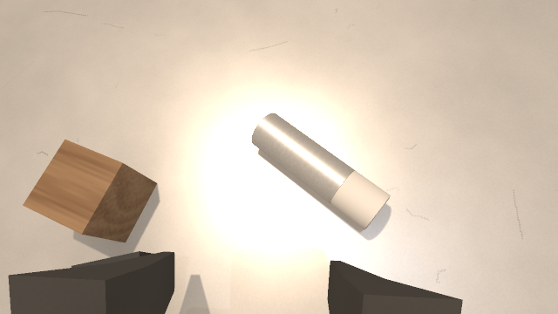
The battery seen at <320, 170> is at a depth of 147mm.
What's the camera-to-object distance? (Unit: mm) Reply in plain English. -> According to the information above, 147mm.
